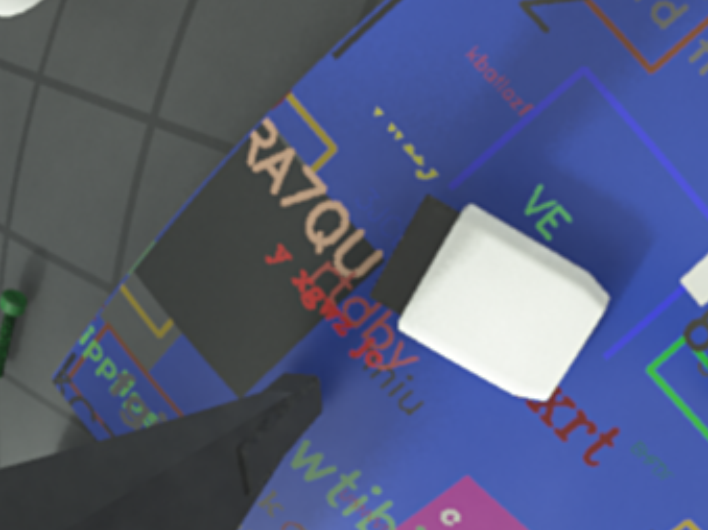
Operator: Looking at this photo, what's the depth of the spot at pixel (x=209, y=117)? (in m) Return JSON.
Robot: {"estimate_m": 0.157}
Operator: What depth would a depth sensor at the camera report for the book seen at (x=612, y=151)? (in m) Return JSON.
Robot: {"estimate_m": 0.114}
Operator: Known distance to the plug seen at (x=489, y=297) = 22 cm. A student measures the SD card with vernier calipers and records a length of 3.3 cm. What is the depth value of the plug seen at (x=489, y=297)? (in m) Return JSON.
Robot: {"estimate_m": 0.22}
